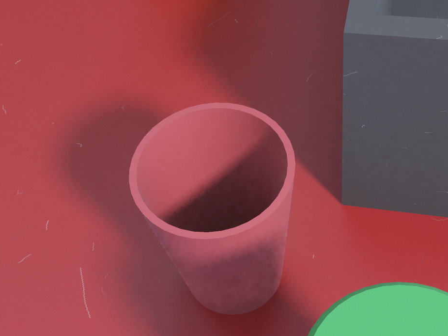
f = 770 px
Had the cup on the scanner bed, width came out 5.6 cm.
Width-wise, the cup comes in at 5.6 cm.
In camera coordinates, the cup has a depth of 32.6 cm.
